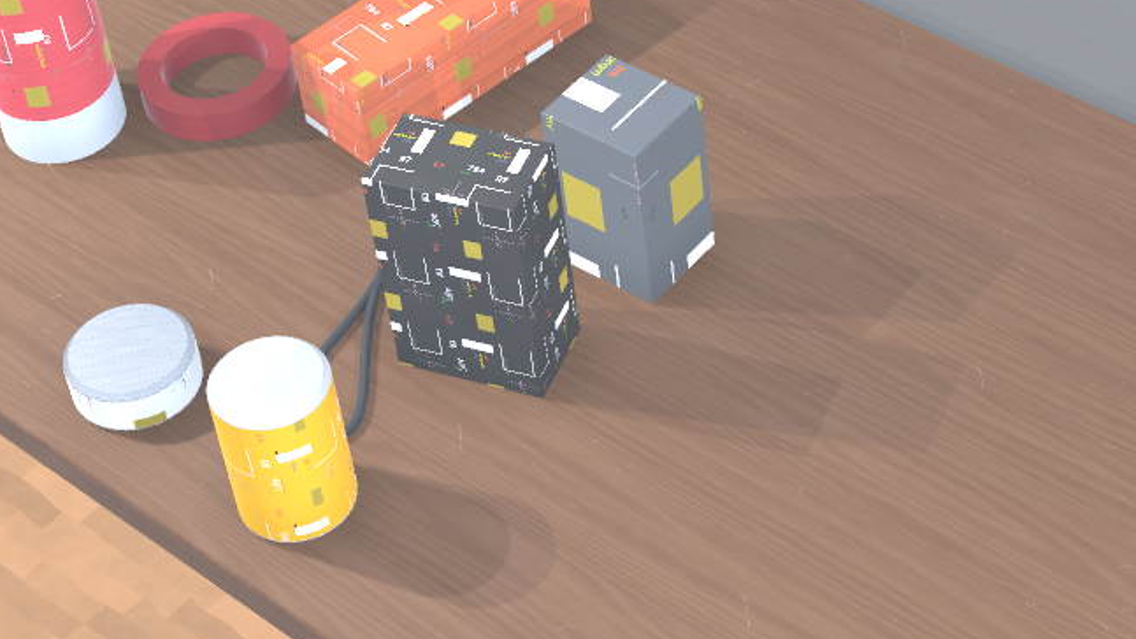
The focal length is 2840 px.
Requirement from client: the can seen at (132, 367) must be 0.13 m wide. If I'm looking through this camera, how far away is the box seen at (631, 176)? 1.74 m.
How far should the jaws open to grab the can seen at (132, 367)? 0.08 m.
